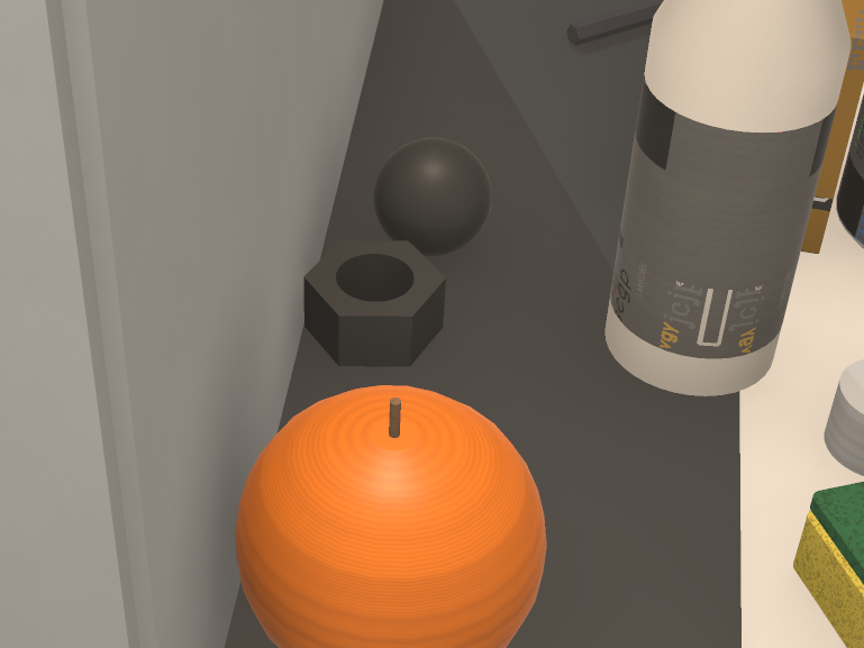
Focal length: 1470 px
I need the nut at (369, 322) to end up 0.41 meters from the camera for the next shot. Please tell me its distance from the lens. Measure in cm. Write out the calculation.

Physical size ≈ 4.3 cm
Endpoints: (304, 302), (442, 304)
Size in the image = sqrt((442 - 304)^2 + (304 - 302)^2) = 138 px
Distance = focal length * physical size / size in the image = 1470 * 4.3 / 138 = 45.8 cm
